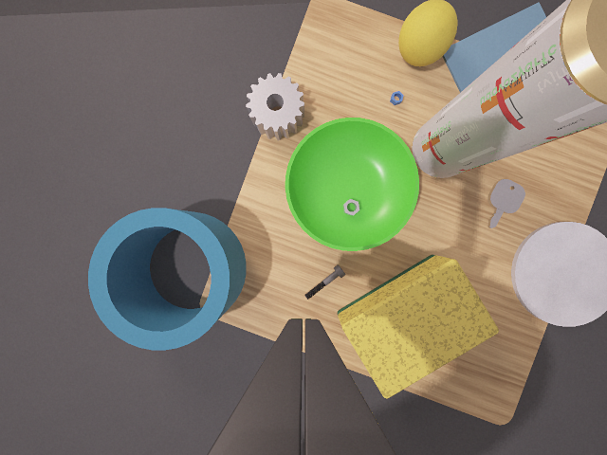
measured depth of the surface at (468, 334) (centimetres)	18.4
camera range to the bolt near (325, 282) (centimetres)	21.1
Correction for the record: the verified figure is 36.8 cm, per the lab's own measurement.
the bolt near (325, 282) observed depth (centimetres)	36.8
